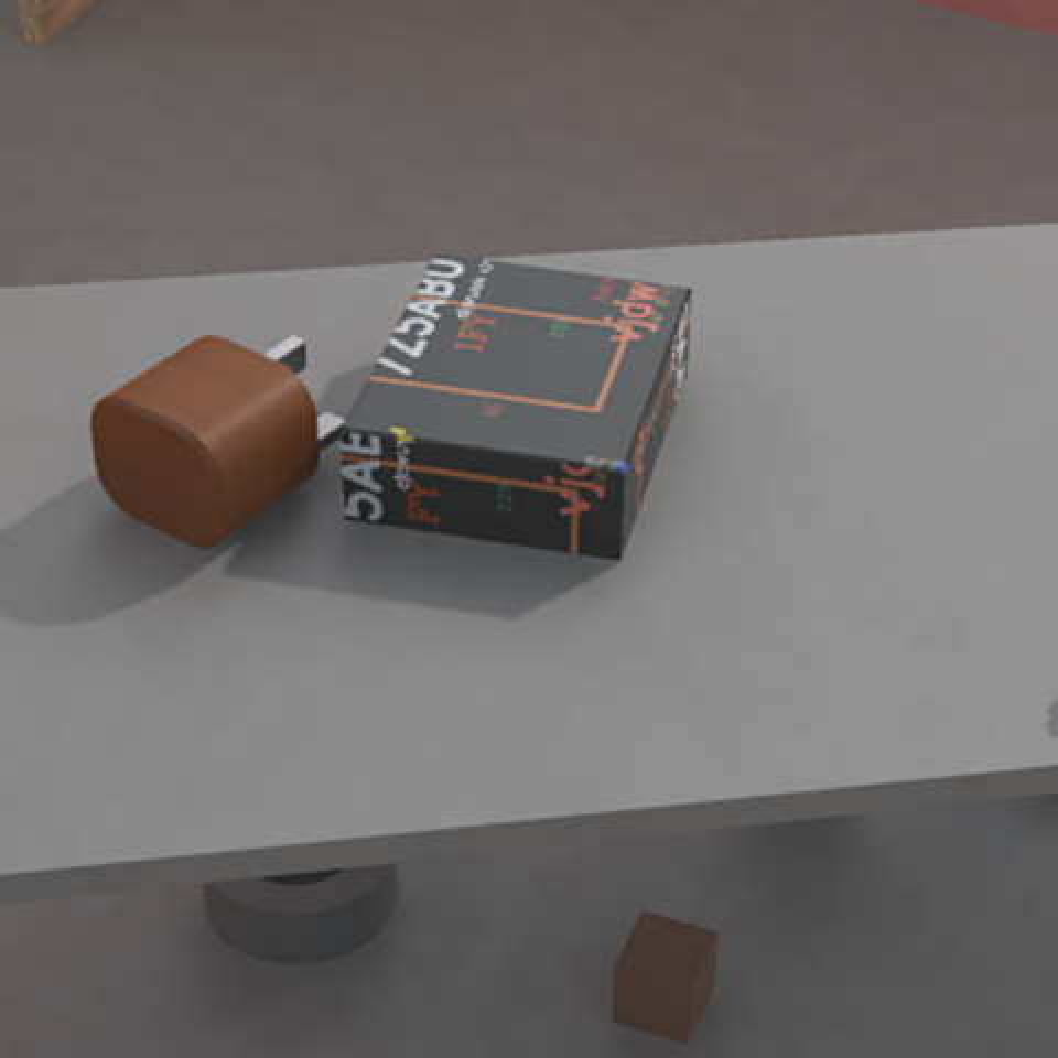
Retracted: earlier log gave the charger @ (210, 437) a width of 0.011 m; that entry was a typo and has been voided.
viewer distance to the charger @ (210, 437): 0.593 m.
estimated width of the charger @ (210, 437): 0.054 m.
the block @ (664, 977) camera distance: 0.657 m.
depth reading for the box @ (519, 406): 0.619 m.
